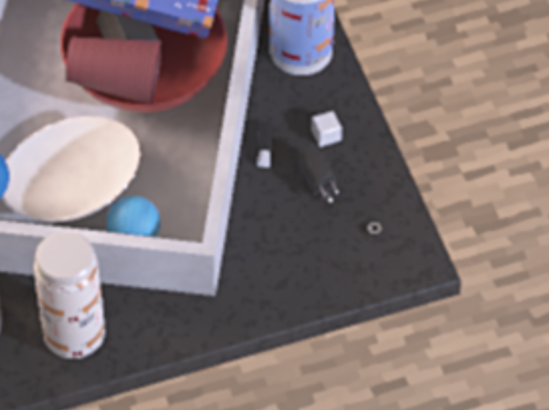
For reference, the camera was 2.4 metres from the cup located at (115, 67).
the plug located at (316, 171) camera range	2.4 metres.
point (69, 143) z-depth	2.5 metres.
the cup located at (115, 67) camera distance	2.4 metres.
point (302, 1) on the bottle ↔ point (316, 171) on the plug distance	0.2 metres.
